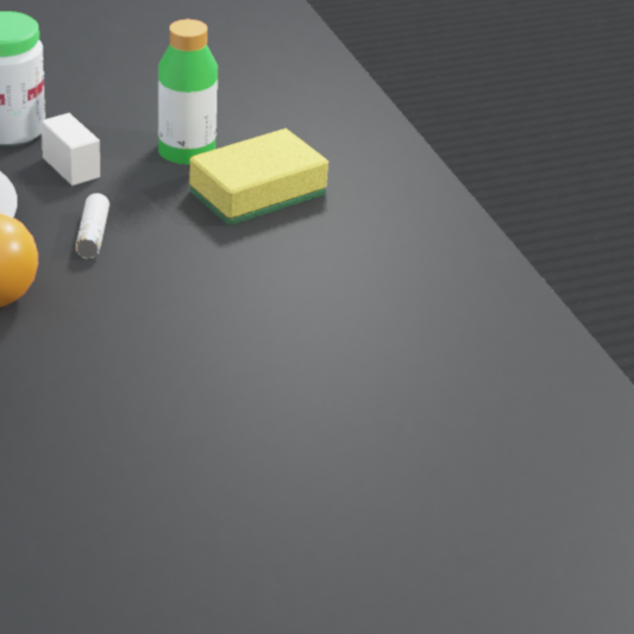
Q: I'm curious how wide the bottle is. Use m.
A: 0.05 meters
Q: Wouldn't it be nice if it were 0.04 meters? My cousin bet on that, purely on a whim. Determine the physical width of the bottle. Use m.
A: 0.05 meters
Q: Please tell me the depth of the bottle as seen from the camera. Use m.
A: 1.33 meters
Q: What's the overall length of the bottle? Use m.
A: 0.12 meters
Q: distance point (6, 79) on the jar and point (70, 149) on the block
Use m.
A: 0.09 meters
